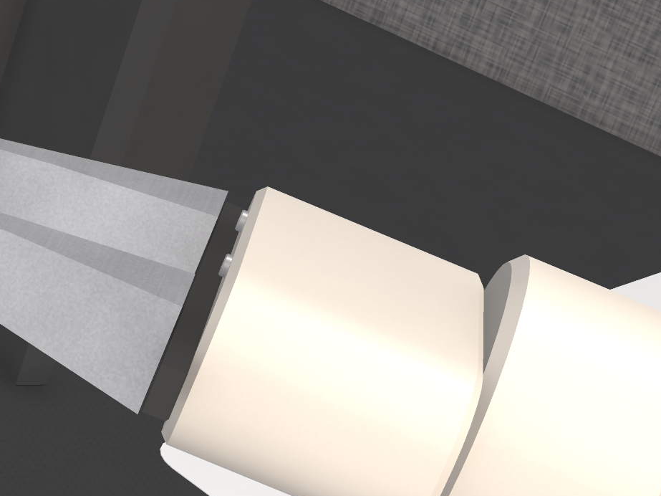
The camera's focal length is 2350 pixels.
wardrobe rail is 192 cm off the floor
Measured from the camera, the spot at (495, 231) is 312 cm away.
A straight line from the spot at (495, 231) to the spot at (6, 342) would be 95.7 cm long.
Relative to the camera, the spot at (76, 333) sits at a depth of 48.1 cm.
